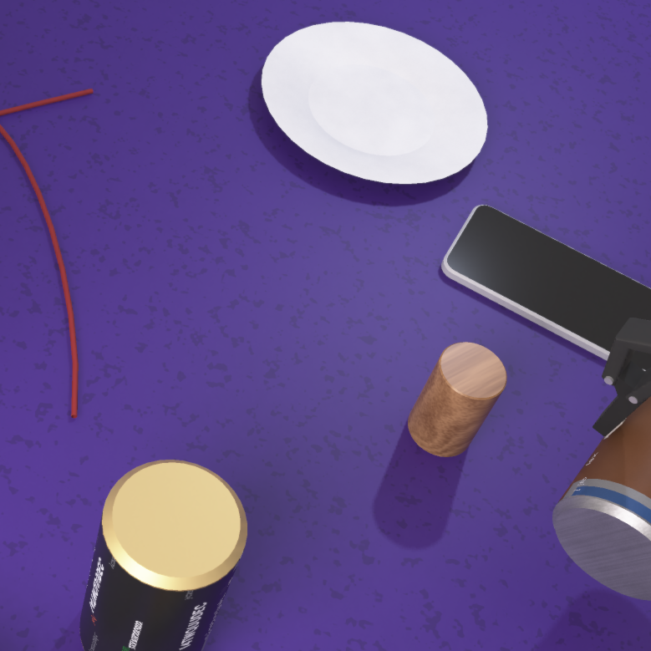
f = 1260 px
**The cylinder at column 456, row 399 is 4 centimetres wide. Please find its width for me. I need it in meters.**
0.04 meters

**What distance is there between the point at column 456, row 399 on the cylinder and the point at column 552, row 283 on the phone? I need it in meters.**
around 0.182 meters

